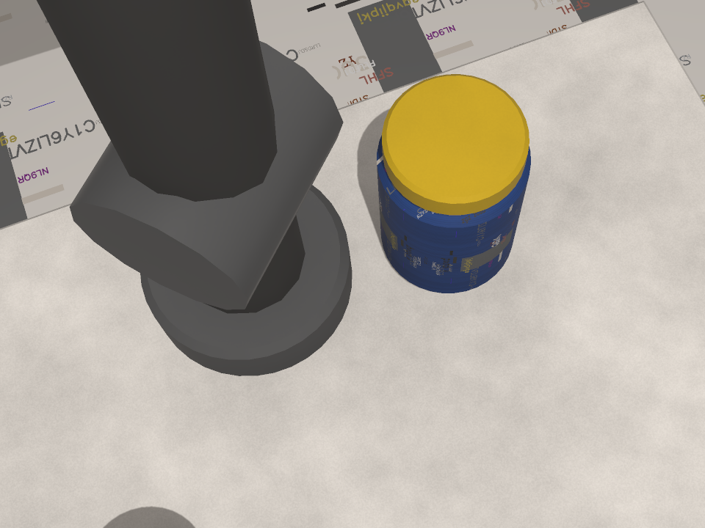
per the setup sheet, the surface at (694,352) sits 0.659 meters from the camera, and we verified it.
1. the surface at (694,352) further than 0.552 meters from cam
yes
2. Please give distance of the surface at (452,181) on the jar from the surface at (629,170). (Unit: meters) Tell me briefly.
Straight line: 0.204 meters.
